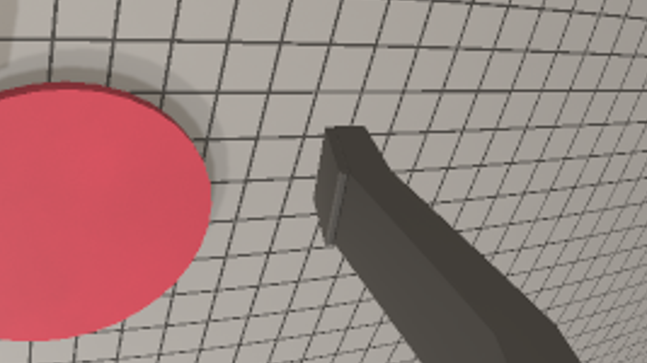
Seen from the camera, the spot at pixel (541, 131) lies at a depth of 27.4 cm.
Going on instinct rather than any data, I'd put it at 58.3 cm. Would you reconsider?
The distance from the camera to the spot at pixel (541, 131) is 27.4 cm.
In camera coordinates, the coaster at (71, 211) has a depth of 19.8 cm.
